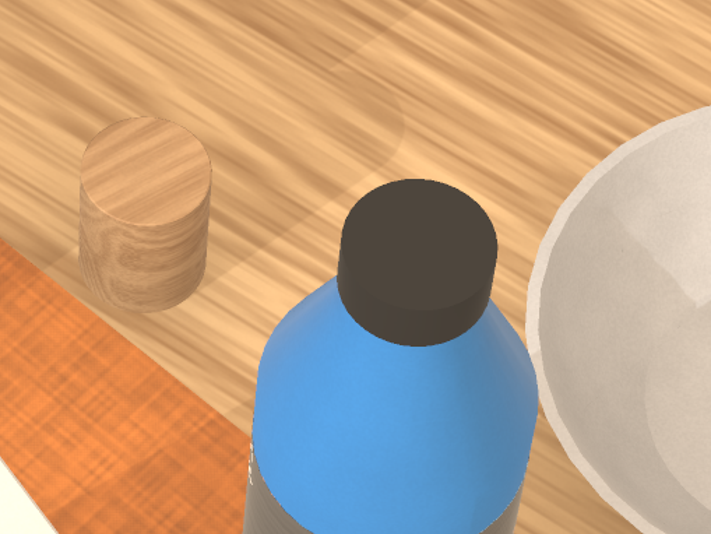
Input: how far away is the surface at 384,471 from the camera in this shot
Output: About 80.9 cm from the camera.
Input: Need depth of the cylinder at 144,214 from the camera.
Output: That's 95.2 cm.
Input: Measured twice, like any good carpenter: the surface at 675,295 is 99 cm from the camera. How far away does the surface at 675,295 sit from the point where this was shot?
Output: That's 99 cm.
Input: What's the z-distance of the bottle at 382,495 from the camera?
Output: It's 81.4 cm away.
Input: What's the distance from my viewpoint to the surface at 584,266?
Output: The depth is 97.3 cm.
